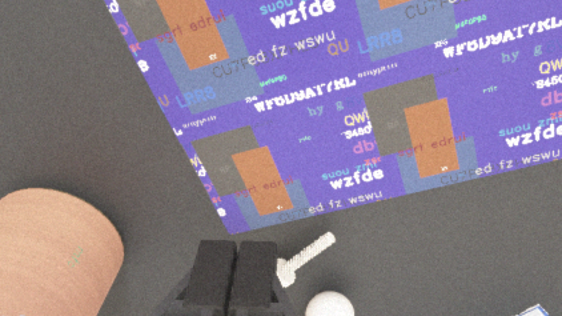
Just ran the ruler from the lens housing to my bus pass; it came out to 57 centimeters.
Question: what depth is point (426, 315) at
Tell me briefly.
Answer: The camera is 26.6 centimeters from point (426, 315).

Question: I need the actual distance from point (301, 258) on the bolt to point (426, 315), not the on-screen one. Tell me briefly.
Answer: Roughly 8.6 centimeters.

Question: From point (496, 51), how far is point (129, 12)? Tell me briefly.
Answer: It comes to 13.3 centimeters.

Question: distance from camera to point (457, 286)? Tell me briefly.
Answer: Roughly 25.2 centimeters.

